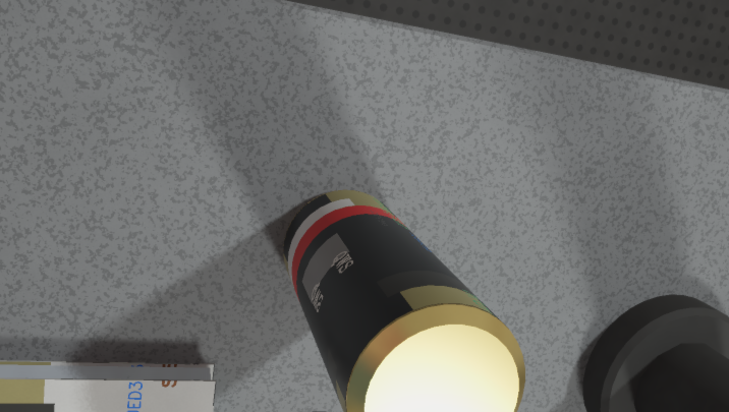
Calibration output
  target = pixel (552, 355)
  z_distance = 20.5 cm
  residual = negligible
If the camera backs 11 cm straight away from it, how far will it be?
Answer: 31.5 cm
